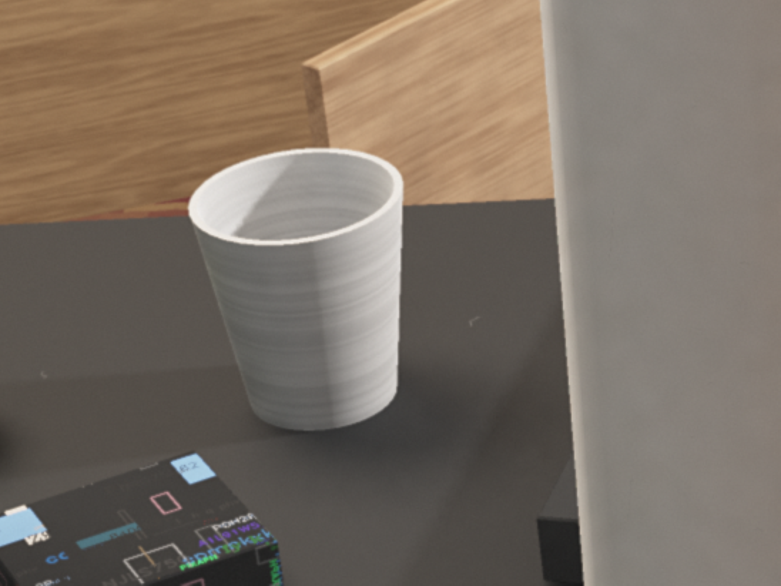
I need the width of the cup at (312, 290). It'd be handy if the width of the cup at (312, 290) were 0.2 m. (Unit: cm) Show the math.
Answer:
Depth ≈ 127.1 cm
Edge pixels: (214, 289), (398, 289)
Size in pixels = 398 - 214 = 184 px
Focal length ≈ 3450 px
Physical size = depth · size in pixels / focal length = 127.1 · 184 / 3450 = 6.8 cm
